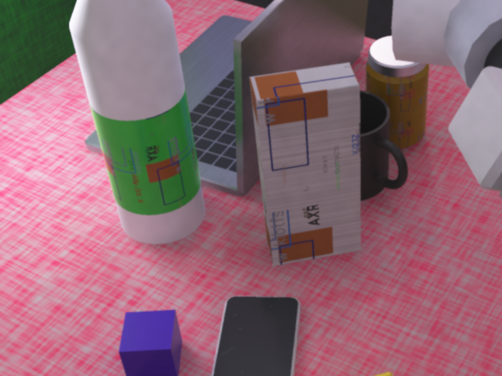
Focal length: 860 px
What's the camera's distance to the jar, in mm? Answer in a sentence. The jar is at a depth of 915 mm.
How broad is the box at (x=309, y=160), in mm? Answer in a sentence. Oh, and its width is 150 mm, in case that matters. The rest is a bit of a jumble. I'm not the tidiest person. The true width of the box at (x=309, y=160) is 150 mm.
